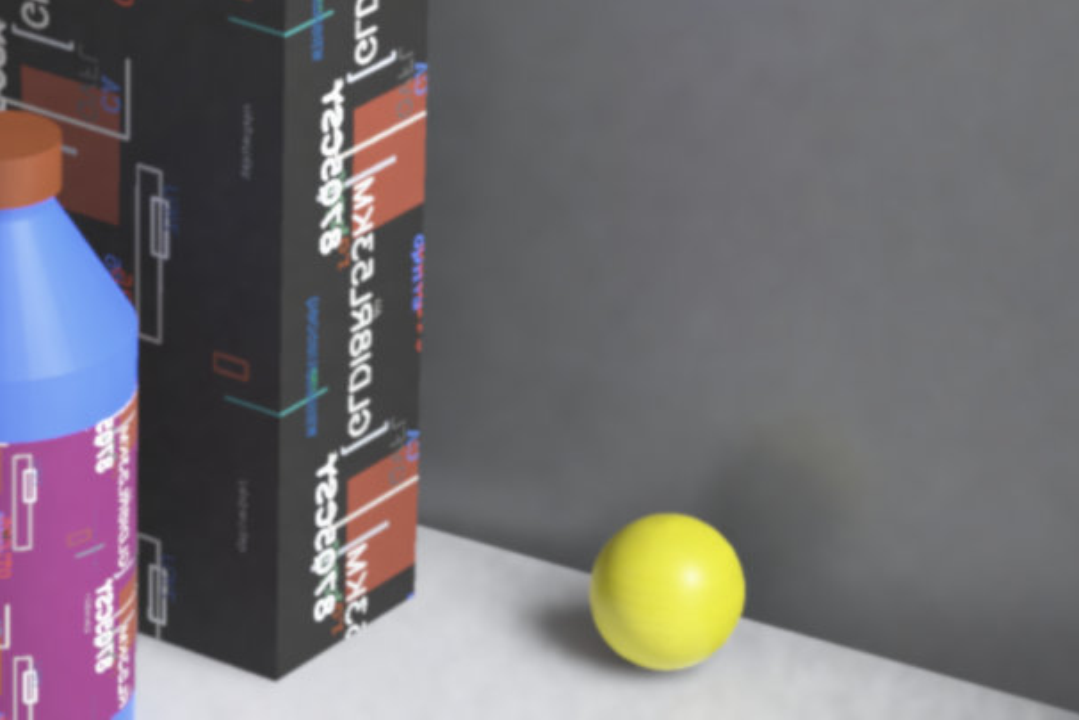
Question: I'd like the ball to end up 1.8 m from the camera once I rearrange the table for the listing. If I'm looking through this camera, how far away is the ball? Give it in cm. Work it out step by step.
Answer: True span ≈ 3.9 cm
Edge pixels: (590, 591), (743, 591)
Span in pixels = 743 - 590 = 153 px
Focal length ≈ 6580 px
Depth = focal length × true span / span in pixels = 6580 × 3.9 / 153 = 167.7 cm
